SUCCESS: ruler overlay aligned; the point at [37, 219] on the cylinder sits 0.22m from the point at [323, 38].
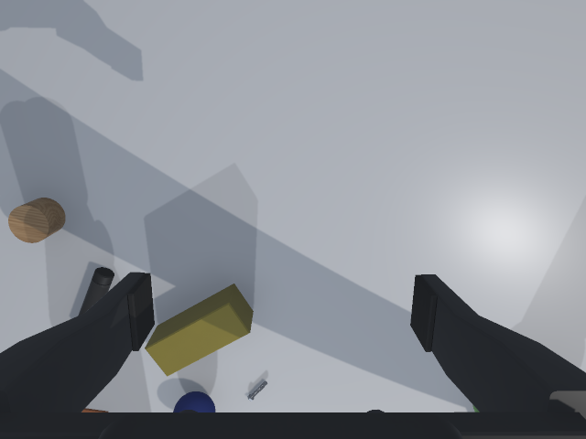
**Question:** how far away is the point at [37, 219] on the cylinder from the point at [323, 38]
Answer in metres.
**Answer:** It comes to 0.22m.

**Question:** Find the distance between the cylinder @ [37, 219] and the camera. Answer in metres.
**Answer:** The depth is 0.271m.

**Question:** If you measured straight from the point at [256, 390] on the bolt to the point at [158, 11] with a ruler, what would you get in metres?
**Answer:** Straight line: 0.284m.

